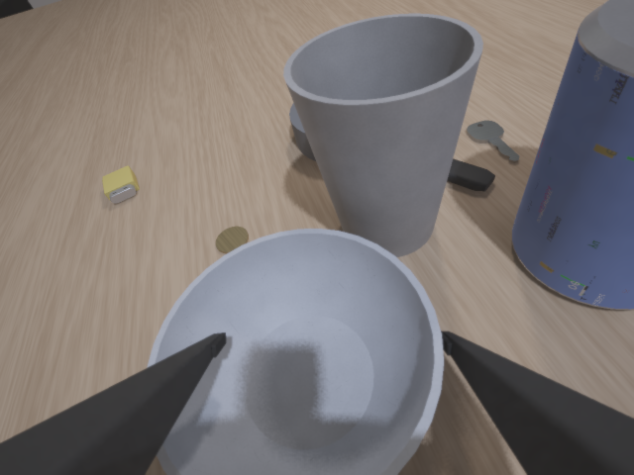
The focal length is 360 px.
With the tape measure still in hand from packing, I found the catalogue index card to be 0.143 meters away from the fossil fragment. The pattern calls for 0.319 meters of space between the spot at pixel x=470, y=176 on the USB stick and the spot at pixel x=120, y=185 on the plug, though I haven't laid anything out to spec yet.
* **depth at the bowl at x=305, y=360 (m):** 0.17
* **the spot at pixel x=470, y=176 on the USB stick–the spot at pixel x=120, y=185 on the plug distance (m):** 0.261
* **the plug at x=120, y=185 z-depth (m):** 0.286
